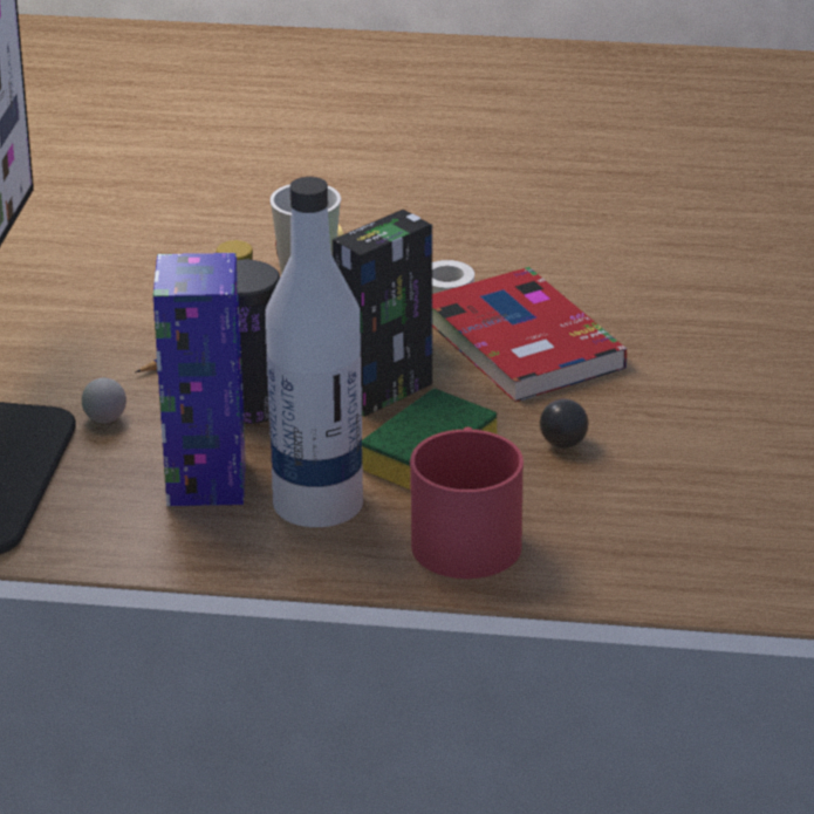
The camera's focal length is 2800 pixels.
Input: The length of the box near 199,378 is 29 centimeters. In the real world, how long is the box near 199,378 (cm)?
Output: No need to estimate: it's 29 cm.
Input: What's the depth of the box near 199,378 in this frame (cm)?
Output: That's 307 cm.
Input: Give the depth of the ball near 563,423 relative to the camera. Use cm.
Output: The camera is 321 cm from the ball near 563,423.
